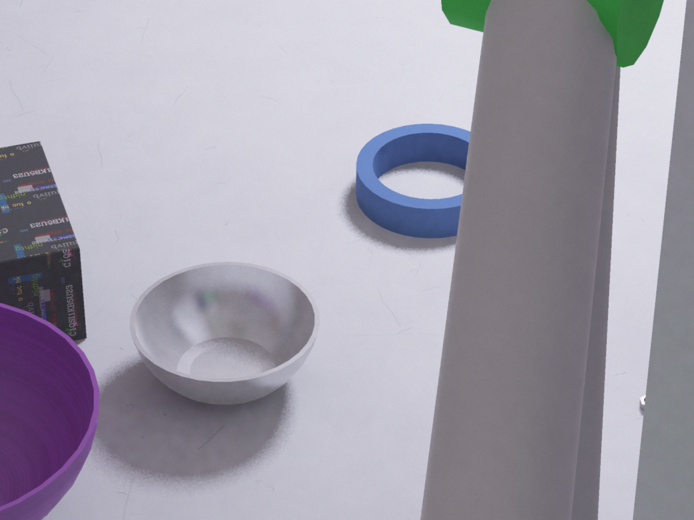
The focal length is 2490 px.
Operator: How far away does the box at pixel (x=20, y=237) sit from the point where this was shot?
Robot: The depth is 5 feet.
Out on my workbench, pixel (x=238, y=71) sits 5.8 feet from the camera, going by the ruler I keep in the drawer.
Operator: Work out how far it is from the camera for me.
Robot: Depth: 5.8 feet.
